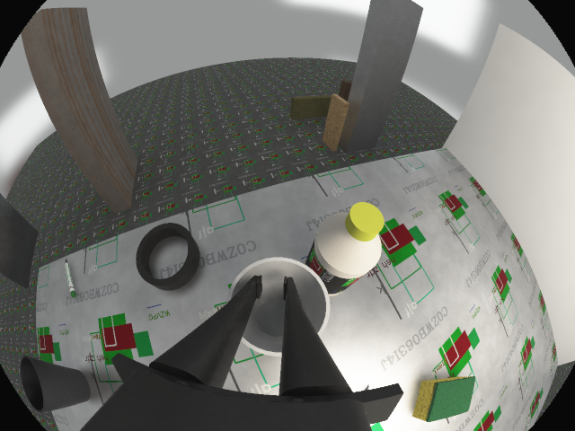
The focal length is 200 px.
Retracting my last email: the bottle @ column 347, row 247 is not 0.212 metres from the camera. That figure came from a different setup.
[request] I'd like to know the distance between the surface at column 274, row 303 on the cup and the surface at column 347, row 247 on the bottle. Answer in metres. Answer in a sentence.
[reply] A straight line from the surface at column 274, row 303 on the cup to the surface at column 347, row 247 on the bottle would be 0.125 metres long.
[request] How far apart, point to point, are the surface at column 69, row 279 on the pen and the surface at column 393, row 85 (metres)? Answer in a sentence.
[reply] The vector from the surface at column 69, row 279 on the pen to the surface at column 393, row 85 has a length of 1.772 metres.
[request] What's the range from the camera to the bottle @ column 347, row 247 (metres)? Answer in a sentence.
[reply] The depth of the bottle @ column 347, row 247 is 0.159 metres.
